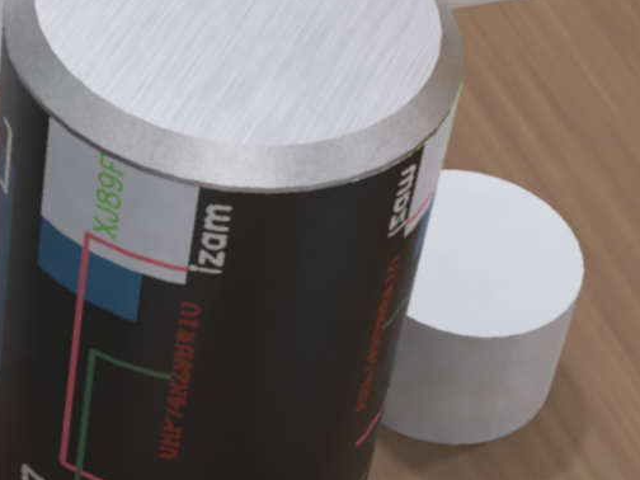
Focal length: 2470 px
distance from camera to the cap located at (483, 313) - 446 mm
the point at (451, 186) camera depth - 468 mm
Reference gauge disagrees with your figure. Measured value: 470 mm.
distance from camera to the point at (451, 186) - 470 mm
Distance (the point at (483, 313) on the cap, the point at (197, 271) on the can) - 114 mm
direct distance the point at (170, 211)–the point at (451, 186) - 141 mm
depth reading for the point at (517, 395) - 459 mm
